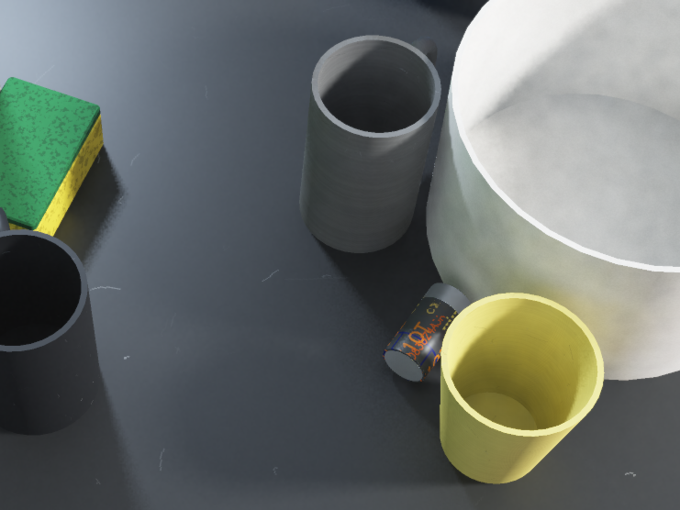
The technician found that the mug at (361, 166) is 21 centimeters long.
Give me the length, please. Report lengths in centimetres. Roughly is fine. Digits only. 21
